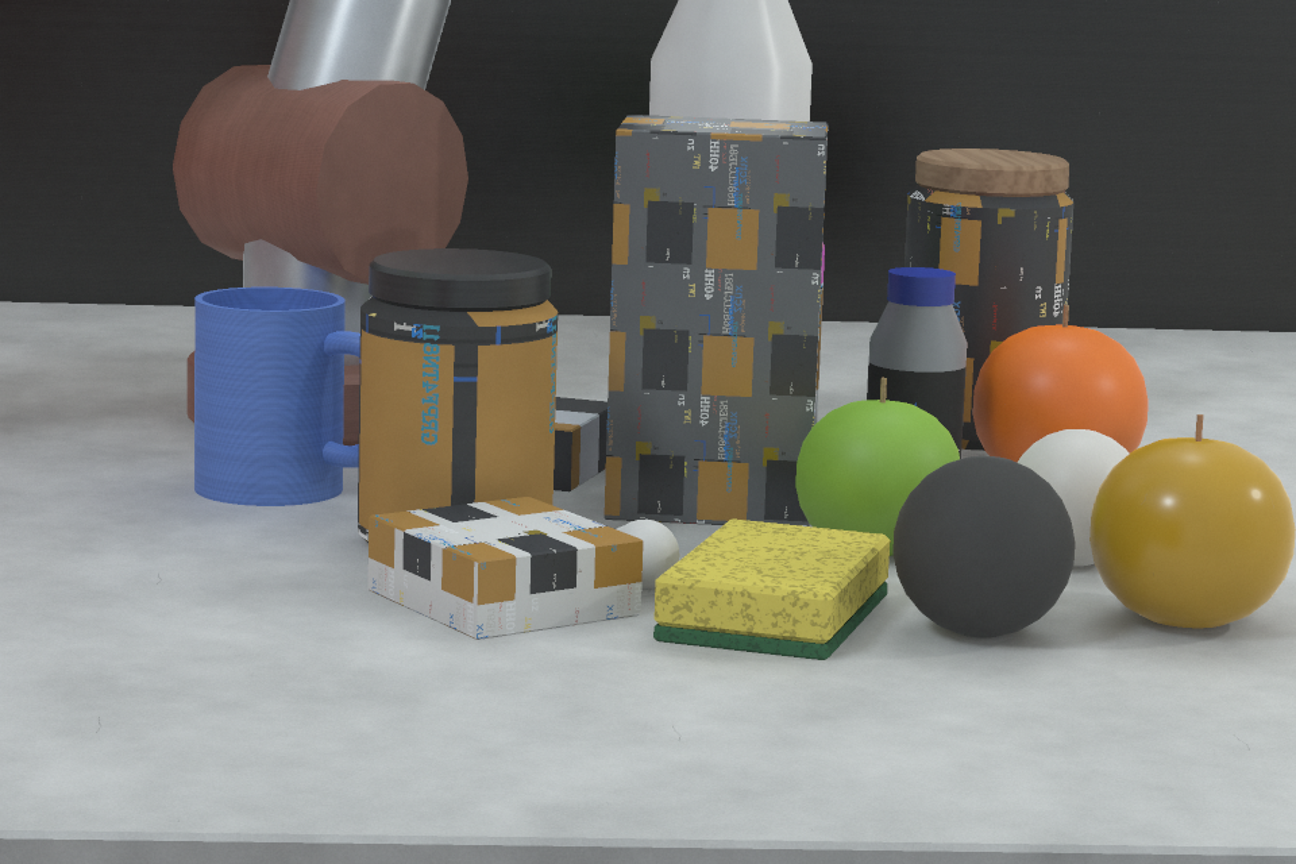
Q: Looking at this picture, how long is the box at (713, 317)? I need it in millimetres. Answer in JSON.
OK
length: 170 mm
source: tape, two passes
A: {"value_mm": 170}
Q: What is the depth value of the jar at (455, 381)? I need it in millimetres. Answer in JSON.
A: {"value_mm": 1188}
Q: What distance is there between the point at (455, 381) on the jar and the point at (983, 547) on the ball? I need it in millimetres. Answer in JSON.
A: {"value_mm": 225}
